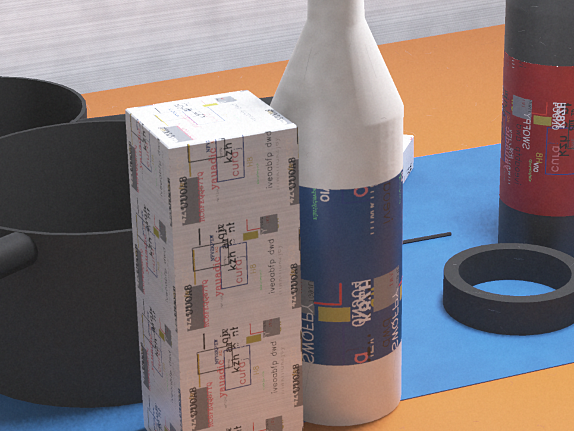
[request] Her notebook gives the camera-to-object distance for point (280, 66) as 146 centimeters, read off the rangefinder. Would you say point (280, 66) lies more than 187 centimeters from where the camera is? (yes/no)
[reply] No.
